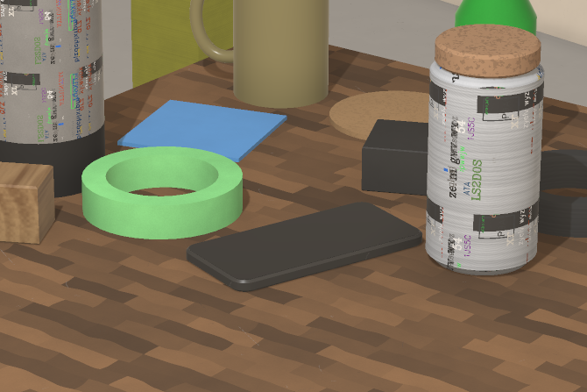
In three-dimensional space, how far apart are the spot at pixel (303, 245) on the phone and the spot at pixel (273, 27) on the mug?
0.29 m.

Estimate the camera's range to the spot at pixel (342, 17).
4.95 m.

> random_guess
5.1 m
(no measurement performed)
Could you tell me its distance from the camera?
4.95 m.

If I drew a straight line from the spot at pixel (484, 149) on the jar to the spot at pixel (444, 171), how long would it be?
0.03 m.

